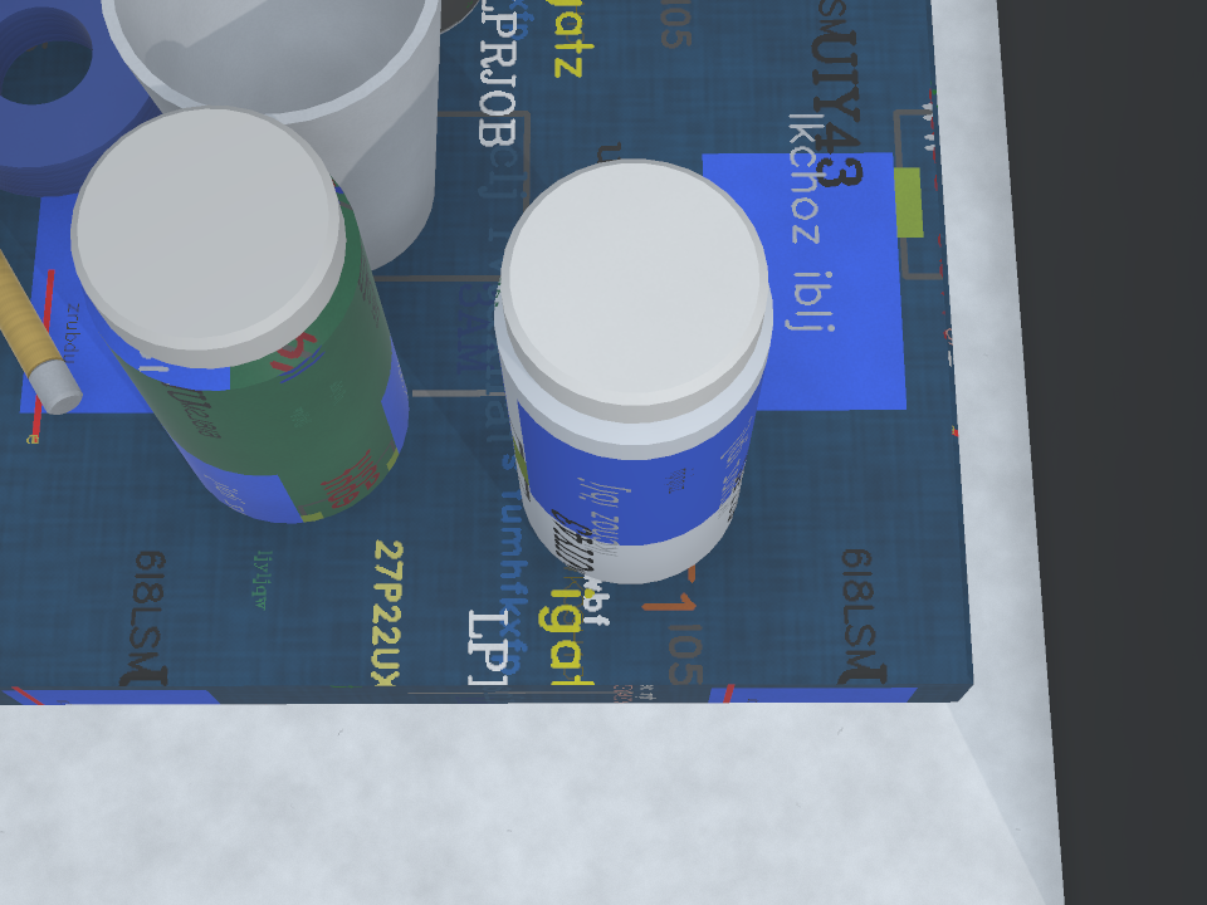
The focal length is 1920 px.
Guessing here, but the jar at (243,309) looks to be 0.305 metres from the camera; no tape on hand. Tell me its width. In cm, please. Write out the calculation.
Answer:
Depth ≈ 43.5 cm
Edges: (137, 389), (360, 236)
Size in the image = √((360 − 137)² + (389 − 236)²) = 270 px
True size = depth × size in the image / focal length = 43.5 × 270 / 1920 = 6.1 cm
